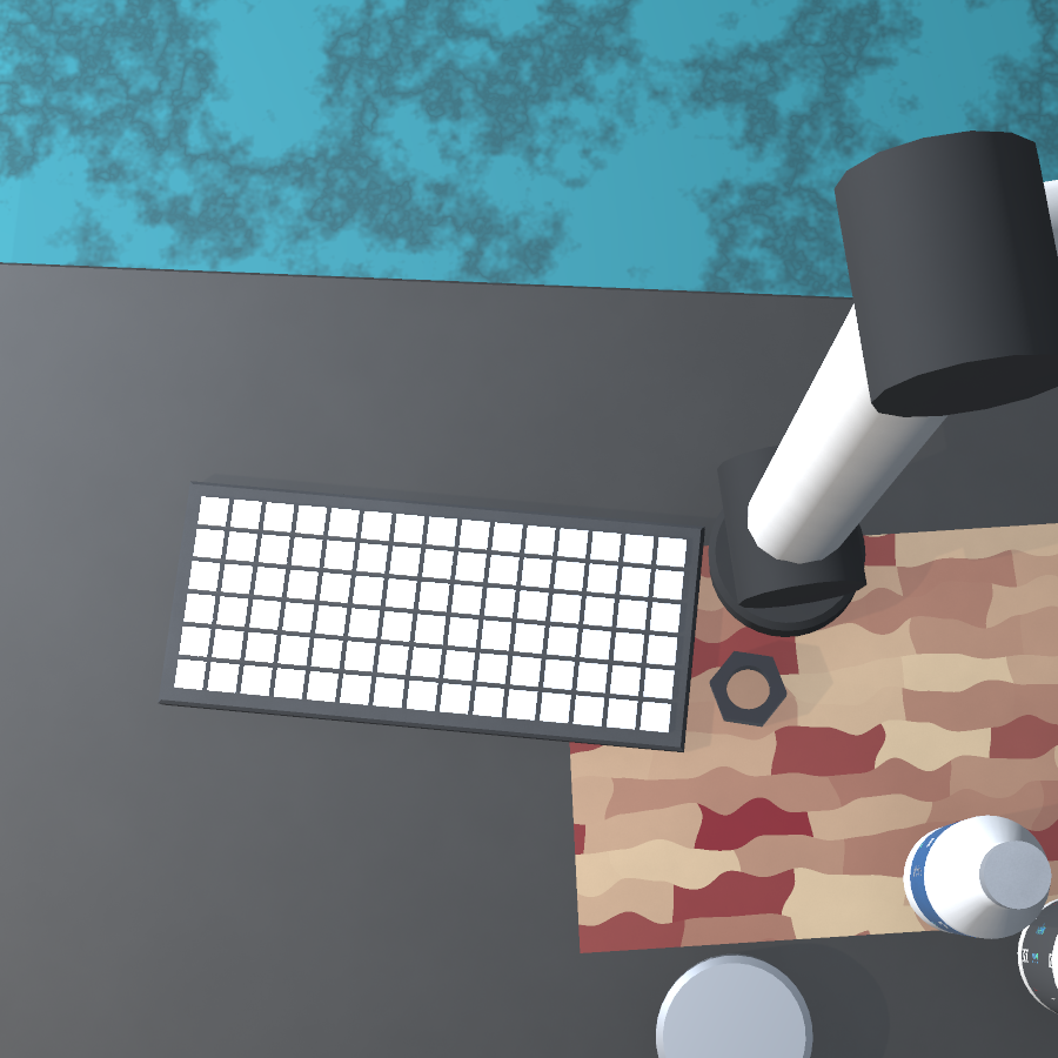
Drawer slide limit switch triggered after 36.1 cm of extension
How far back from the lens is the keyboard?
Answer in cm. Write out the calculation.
Actual size: about 30.0 cm
Edges: (174, 591), (693, 639)
Size in pixels = sqrt((693 - 174)^2 + (639 - 591)^2) = 521 px
Focal length: about 1920 px
Depth = focal length * actual size / size in pixels = 1920 * 30.0 / 521 = 110.6 cm
